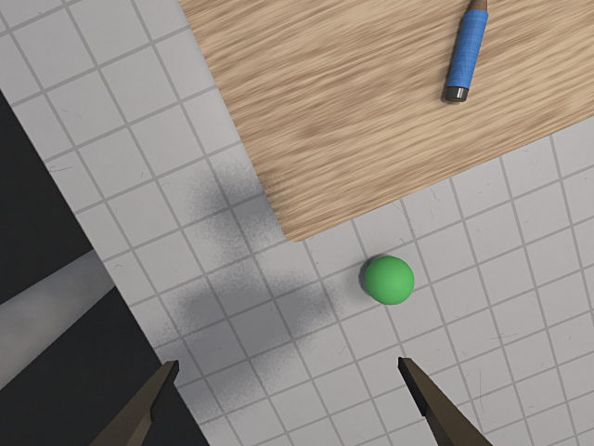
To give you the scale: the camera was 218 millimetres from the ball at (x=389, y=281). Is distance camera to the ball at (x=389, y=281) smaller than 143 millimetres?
No
